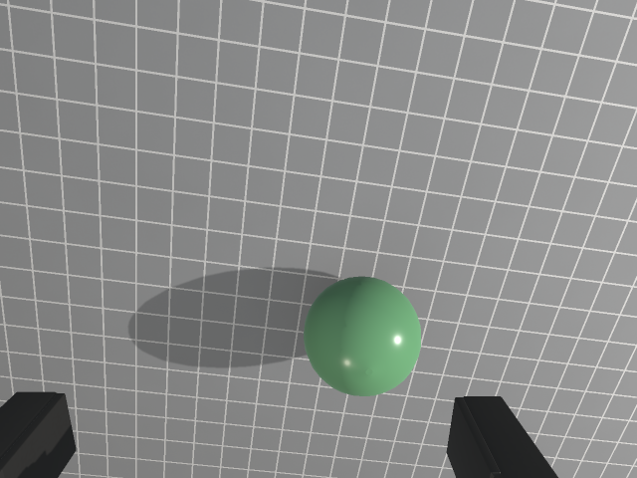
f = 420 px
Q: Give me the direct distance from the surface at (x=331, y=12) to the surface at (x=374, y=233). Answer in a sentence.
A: My estimate is 0.104 meters.
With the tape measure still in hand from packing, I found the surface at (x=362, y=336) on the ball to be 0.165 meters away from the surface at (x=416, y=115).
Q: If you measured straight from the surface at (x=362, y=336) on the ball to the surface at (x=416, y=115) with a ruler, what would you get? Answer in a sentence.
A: I'll go with the given 0.165 meters.
